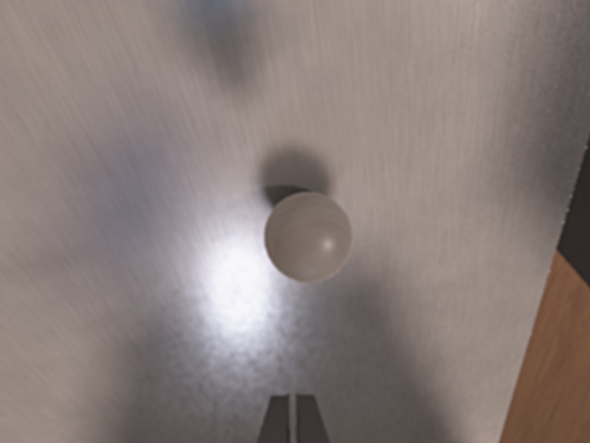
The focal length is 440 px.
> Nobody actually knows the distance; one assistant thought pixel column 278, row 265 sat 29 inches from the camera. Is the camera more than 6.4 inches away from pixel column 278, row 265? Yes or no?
yes
